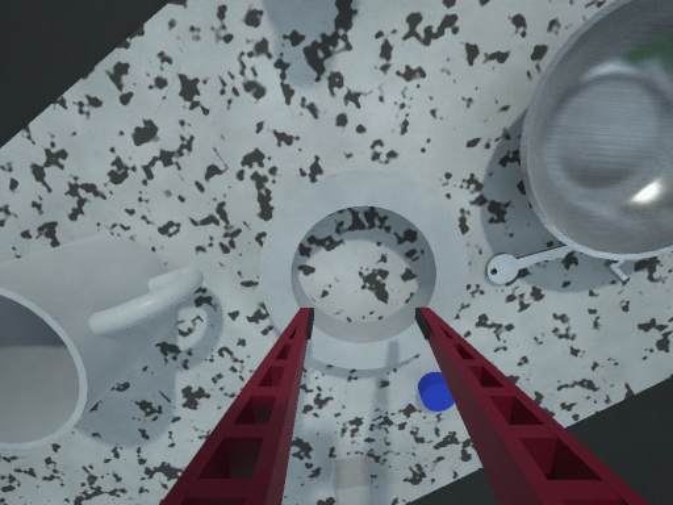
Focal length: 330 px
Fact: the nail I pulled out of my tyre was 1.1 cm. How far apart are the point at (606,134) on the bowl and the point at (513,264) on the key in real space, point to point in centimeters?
8.1
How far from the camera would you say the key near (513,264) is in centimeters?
18.9
